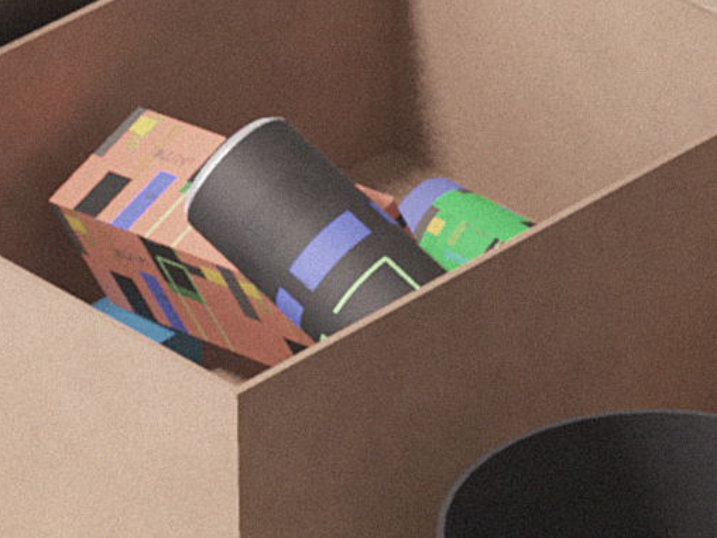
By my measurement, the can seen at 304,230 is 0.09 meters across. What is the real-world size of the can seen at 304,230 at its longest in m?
0.15

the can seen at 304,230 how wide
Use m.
0.09

